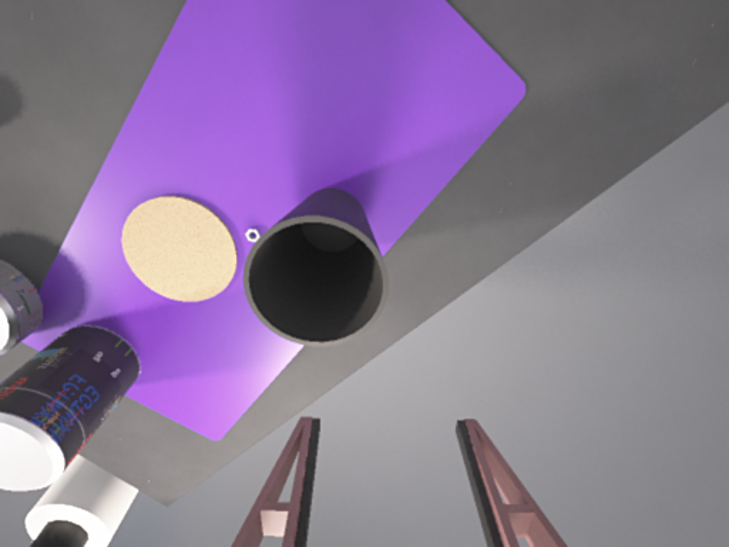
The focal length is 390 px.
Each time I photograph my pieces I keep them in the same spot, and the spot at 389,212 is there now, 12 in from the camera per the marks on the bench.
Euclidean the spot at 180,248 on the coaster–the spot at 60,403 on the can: 5.3 in
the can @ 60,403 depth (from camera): 10.8 in
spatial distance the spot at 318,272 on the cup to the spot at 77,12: 8.9 in
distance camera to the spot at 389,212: 12 in
